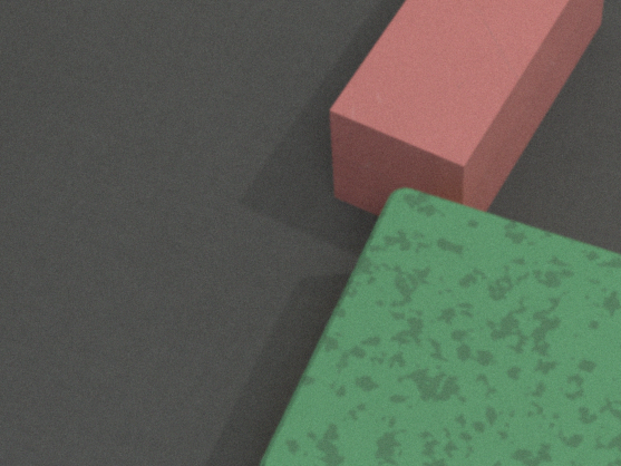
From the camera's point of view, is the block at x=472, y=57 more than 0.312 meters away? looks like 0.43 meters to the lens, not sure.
yep
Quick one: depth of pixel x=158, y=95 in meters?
0.42 meters
